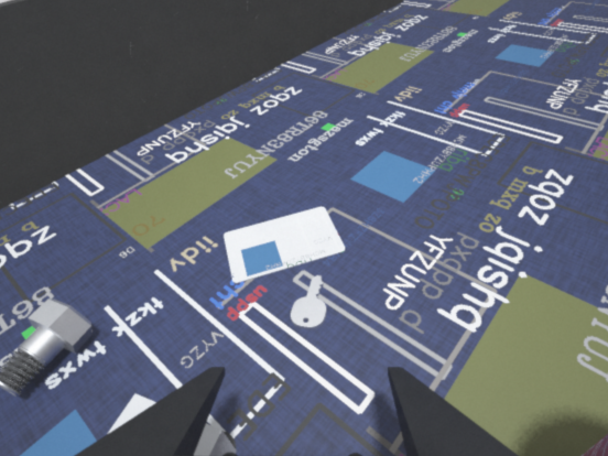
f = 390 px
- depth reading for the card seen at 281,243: 307 mm
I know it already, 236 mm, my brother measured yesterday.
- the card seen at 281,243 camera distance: 236 mm
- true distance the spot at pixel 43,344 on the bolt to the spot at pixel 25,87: 324 mm
